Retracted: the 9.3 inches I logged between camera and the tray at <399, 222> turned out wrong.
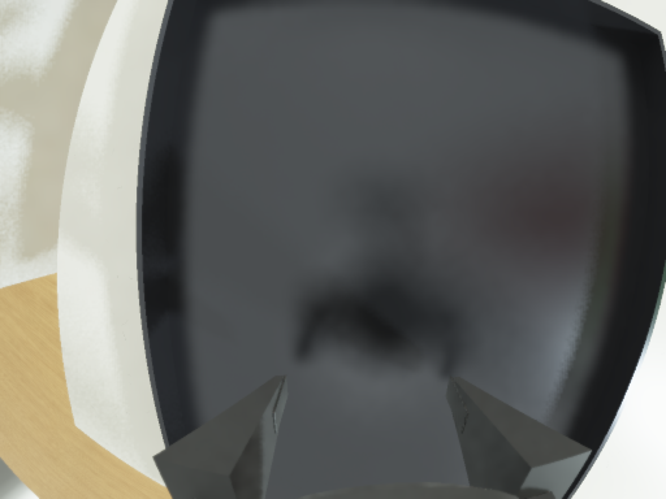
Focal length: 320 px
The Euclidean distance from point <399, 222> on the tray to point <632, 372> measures 5.1 inches.
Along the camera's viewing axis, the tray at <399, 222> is 4.5 inches out.
